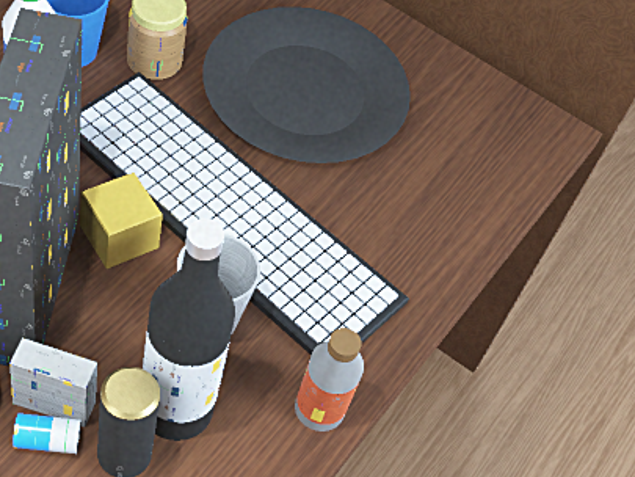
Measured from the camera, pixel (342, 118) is 144.7 centimetres away.
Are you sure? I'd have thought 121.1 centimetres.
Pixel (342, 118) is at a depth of 144.7 centimetres.
